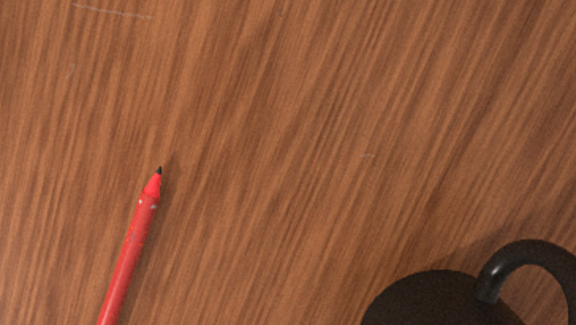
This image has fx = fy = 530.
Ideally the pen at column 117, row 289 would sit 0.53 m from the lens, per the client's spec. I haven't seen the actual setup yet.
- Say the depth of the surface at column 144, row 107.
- 0.217 m
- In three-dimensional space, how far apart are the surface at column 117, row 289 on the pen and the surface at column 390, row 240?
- 0.126 m
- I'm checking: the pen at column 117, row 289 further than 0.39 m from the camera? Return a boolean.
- False
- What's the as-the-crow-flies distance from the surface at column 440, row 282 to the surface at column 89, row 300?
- 0.162 m
